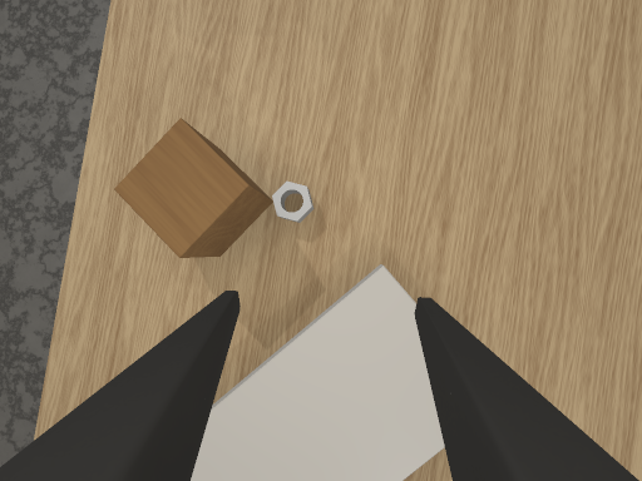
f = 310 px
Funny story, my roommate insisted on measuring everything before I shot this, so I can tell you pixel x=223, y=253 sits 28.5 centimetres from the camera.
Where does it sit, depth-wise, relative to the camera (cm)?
28.5

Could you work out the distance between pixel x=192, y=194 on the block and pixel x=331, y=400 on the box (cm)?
18.9

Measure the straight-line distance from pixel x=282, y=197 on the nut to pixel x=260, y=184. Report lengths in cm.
3

